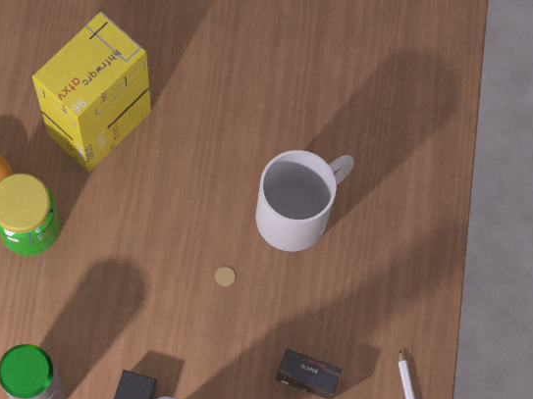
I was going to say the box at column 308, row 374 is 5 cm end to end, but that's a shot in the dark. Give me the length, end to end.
6 cm

